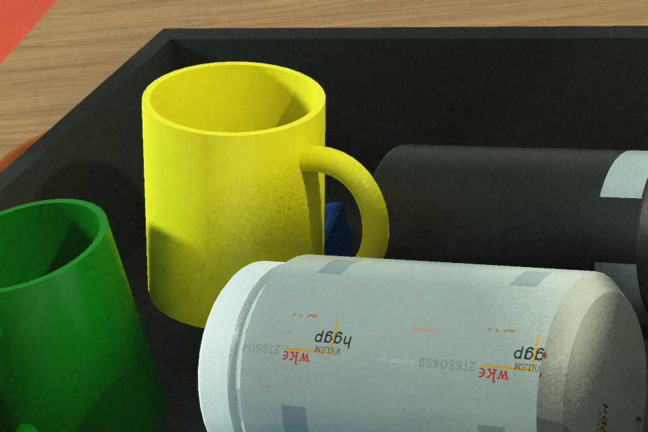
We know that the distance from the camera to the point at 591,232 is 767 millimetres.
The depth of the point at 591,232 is 767 millimetres.
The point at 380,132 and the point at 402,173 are 129 millimetres apart.
